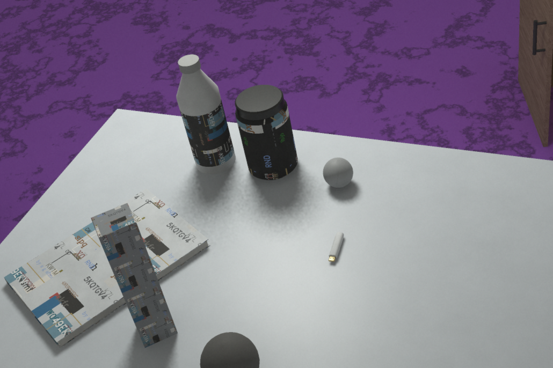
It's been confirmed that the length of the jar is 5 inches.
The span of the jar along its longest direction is 5 inches.
